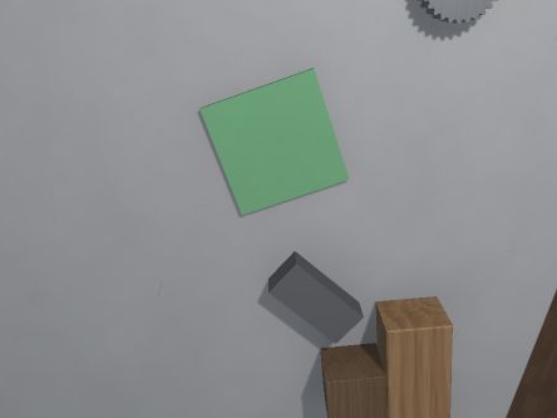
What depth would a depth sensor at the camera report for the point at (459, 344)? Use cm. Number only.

45.7

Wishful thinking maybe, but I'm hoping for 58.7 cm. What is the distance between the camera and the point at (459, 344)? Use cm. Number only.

45.7

